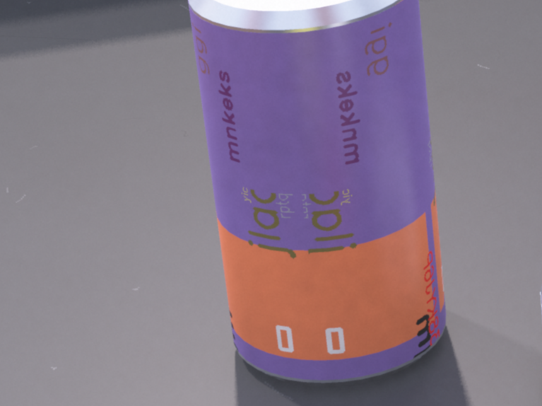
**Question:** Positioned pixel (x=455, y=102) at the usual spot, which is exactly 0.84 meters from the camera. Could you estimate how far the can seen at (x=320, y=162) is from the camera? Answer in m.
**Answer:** approx. 0.642 meters

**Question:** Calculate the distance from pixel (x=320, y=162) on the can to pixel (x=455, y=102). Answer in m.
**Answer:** approx. 0.206 meters

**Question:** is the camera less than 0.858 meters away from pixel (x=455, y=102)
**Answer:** yep

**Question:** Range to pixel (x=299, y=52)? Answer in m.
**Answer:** approx. 0.628 meters

